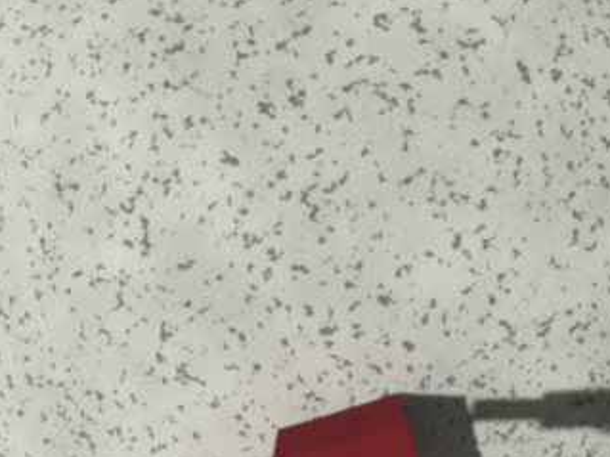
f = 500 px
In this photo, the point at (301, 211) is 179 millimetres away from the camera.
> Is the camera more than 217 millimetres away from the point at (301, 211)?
no
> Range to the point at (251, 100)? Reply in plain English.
176 millimetres.
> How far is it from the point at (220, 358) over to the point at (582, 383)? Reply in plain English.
Straight line: 148 millimetres.
